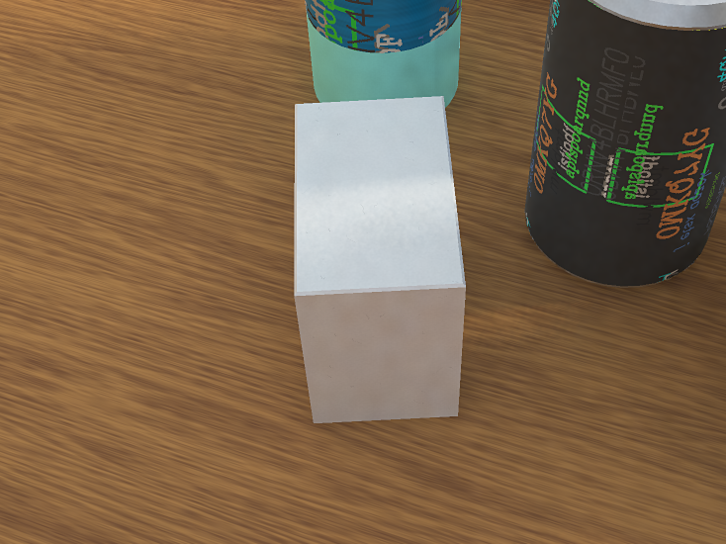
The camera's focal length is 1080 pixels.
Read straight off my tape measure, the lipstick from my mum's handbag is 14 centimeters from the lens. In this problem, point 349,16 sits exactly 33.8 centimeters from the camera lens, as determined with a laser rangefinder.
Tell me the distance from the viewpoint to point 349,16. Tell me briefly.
It's 33.8 centimeters away.

